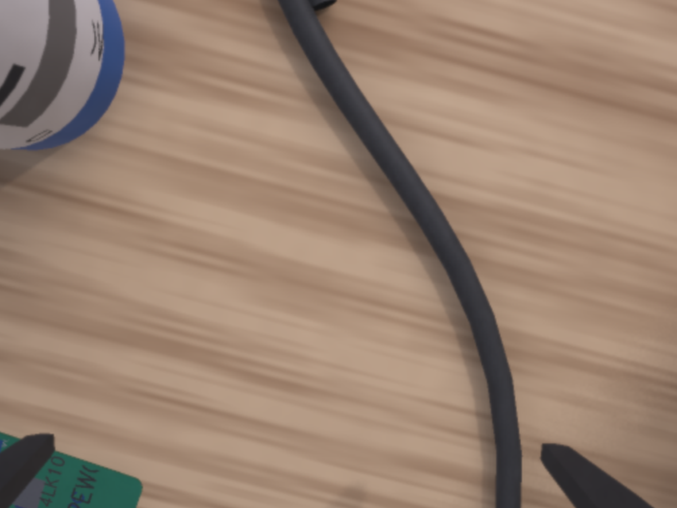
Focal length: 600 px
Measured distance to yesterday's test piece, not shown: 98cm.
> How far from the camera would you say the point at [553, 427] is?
about 16.7cm
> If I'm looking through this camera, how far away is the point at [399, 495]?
about 16.9cm
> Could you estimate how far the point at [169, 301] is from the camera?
about 15.8cm
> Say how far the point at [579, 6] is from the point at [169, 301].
about 12.7cm
